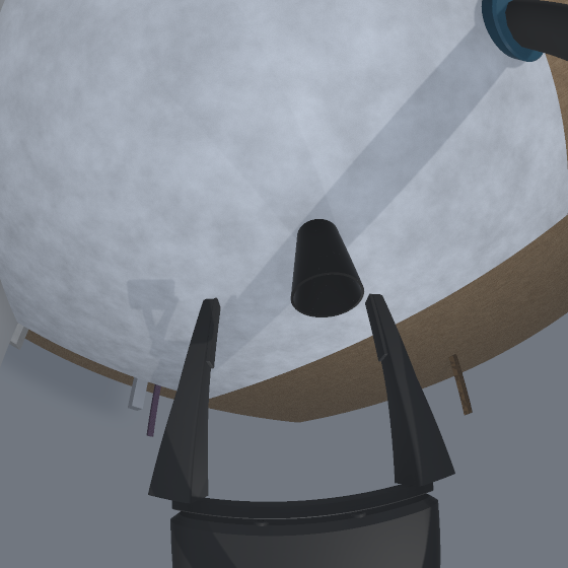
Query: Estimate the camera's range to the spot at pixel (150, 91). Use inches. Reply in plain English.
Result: 6.6 in or so.
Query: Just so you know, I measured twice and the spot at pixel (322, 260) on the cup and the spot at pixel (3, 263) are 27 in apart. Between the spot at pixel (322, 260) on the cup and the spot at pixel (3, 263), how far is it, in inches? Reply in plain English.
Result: Based on your figure, 27 in.
